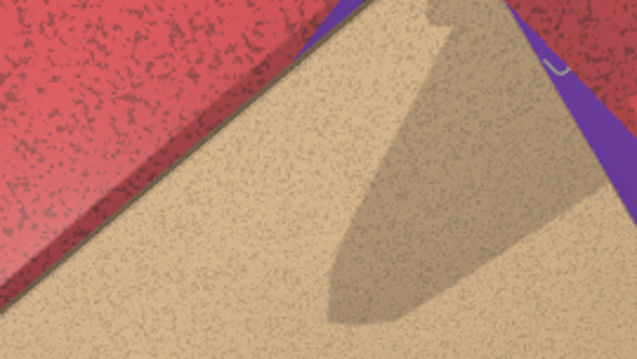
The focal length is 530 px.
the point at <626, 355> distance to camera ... 0.17 meters
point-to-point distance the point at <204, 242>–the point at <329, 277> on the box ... 0.04 meters
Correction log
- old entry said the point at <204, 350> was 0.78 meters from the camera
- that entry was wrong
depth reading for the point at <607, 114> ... 0.17 meters
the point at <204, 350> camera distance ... 0.16 meters
